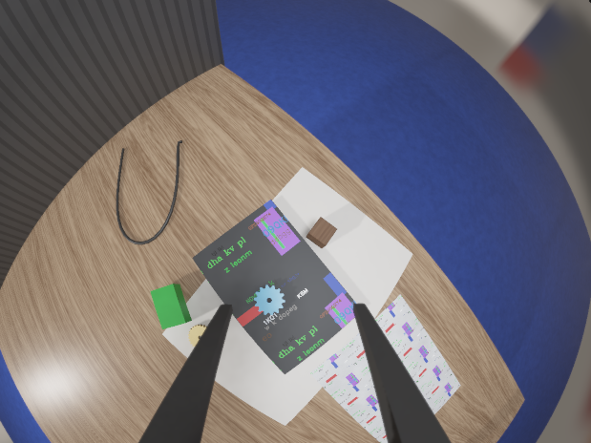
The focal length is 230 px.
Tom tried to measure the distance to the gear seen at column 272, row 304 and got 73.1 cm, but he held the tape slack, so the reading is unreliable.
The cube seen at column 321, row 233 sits 35.6 cm from the camera.
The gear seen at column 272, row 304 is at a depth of 33.3 cm.
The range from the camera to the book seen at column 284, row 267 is 36 cm.
